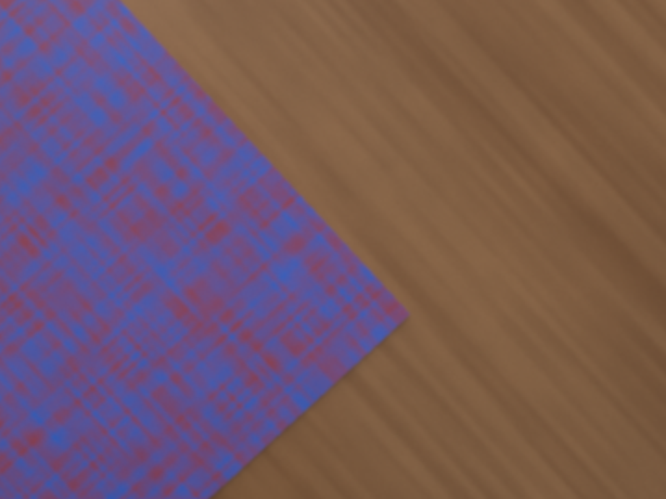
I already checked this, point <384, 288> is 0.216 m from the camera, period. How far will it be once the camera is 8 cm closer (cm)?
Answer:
13.6 cm.
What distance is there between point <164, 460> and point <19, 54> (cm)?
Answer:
10.5 cm.
